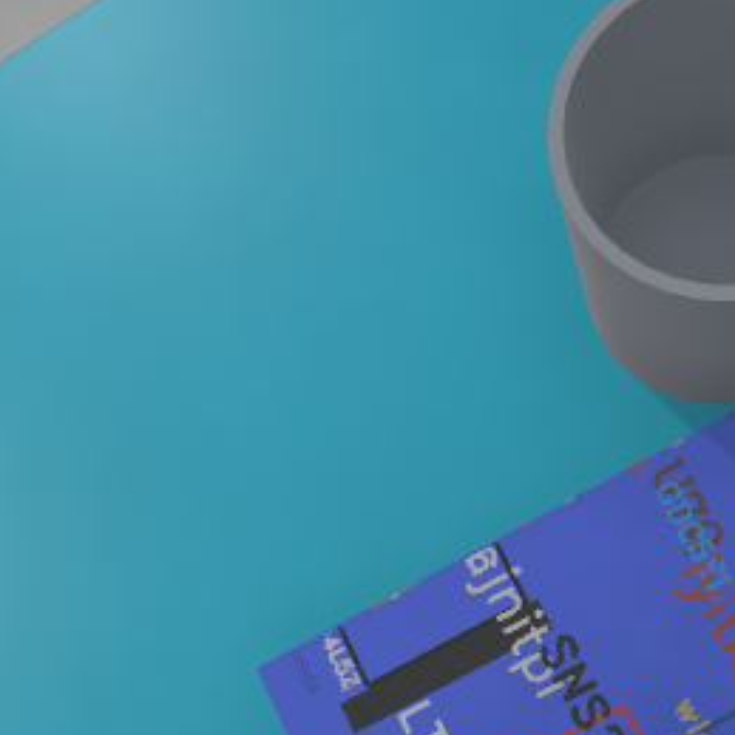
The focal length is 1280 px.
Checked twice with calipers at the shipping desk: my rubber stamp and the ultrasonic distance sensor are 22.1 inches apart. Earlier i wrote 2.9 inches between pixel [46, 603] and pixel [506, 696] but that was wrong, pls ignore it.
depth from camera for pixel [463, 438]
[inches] 13.4 inches
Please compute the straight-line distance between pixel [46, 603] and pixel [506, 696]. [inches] 5.2 inches
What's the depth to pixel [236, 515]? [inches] 13.8 inches
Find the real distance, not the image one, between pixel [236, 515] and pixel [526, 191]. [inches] 4.7 inches
